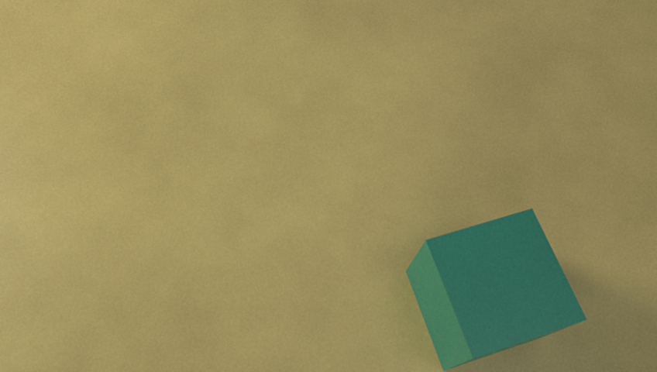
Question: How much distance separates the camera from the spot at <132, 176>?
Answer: 0.232 meters.

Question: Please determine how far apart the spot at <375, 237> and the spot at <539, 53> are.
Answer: 0.126 meters.

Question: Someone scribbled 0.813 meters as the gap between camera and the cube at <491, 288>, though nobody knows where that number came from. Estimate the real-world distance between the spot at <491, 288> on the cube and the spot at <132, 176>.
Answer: 0.15 meters.

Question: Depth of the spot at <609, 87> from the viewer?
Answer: 0.26 meters.

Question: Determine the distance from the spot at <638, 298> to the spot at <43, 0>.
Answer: 0.298 meters.

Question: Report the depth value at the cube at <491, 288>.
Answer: 0.178 meters.

